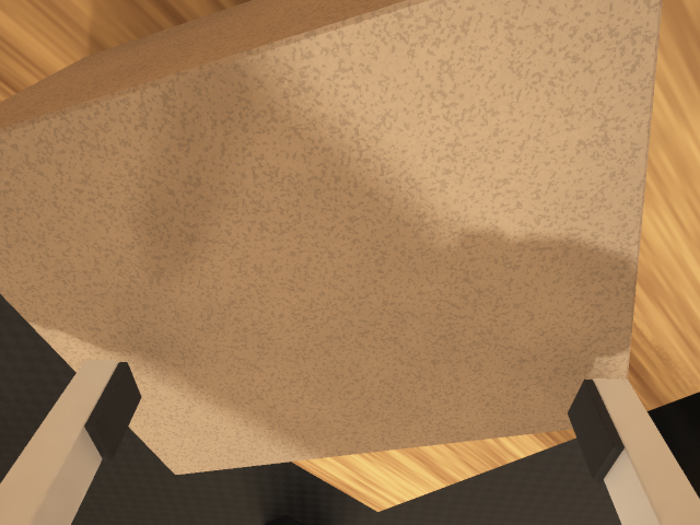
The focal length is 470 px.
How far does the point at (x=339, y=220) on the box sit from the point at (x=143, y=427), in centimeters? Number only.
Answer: 9.5
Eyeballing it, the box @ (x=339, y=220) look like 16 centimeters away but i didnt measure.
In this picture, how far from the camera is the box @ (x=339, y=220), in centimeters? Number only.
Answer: 9.3
